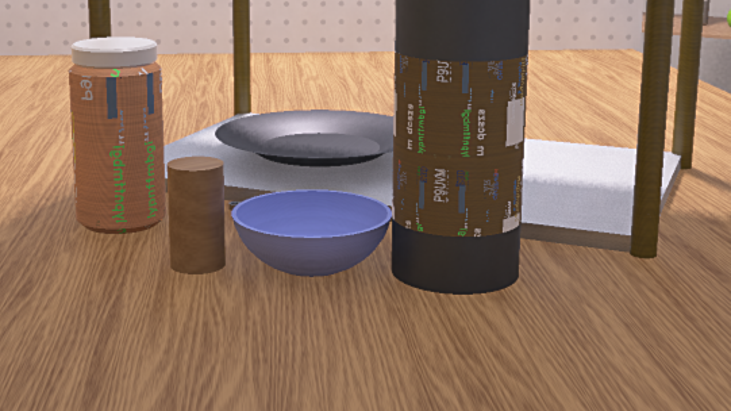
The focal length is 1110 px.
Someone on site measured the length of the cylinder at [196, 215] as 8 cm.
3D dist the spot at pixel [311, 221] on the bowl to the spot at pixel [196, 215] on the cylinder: 10 cm
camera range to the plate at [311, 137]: 109 cm
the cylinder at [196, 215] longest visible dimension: 8 cm
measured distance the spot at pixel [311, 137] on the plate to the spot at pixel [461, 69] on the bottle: 41 cm
